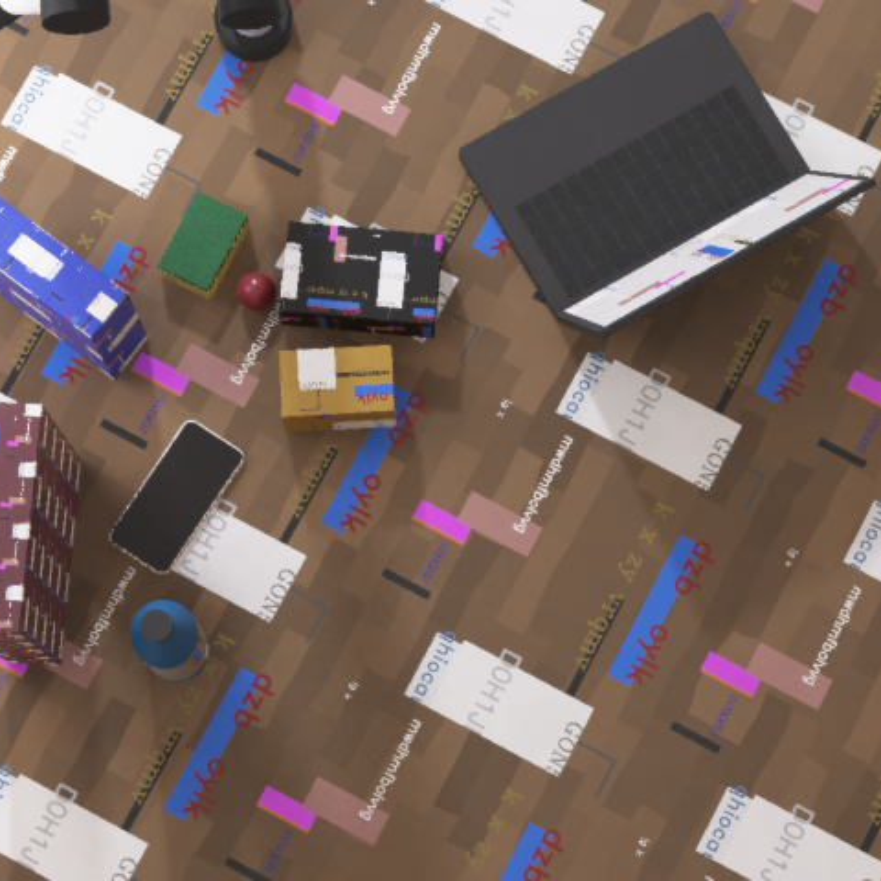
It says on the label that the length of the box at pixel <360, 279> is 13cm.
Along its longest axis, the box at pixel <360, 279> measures 13cm.
